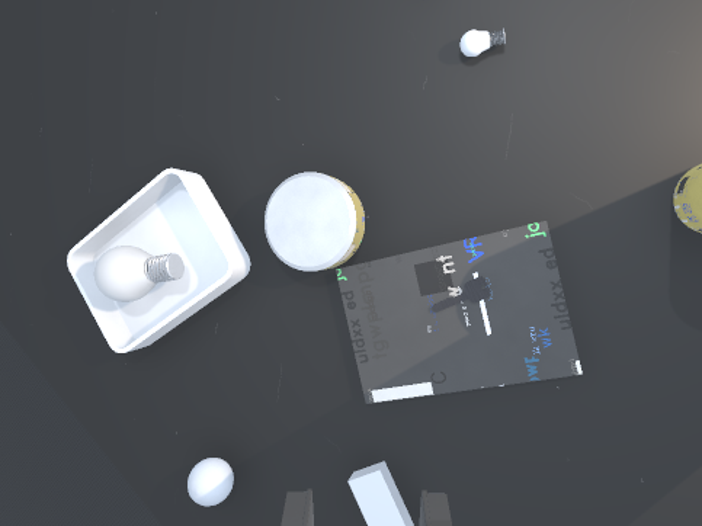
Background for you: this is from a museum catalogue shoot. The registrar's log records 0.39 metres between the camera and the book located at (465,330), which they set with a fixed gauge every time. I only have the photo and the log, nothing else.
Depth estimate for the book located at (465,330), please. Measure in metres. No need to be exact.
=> The camera is 0.39 metres from the book located at (465,330).
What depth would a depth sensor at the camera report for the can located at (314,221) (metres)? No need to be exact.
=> 0.4 metres from the camera.
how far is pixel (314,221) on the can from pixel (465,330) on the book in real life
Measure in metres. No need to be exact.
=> I get 0.16 metres.
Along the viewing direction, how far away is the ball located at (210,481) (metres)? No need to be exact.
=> Depth: 0.44 metres.
